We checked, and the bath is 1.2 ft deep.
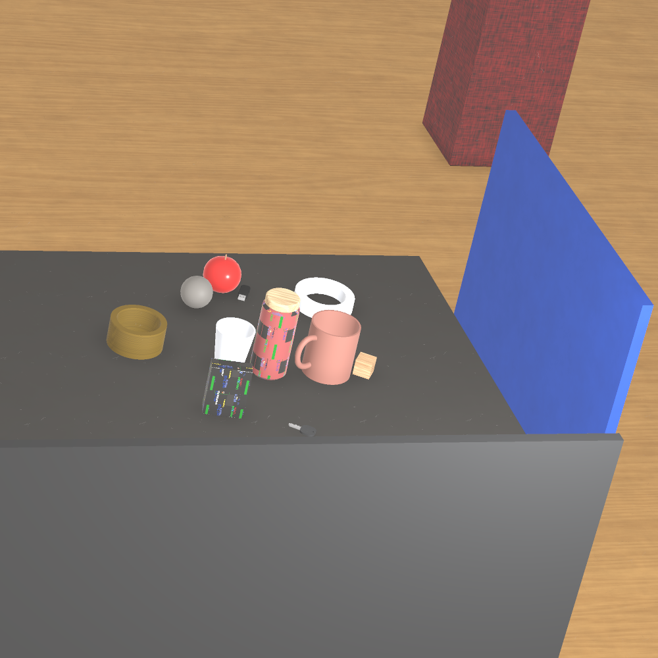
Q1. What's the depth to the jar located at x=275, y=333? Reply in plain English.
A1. Roughly 15.1 ft from the viewpoint.

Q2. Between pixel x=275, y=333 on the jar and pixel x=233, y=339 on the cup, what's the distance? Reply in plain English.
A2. It comes to 0.2 ft.

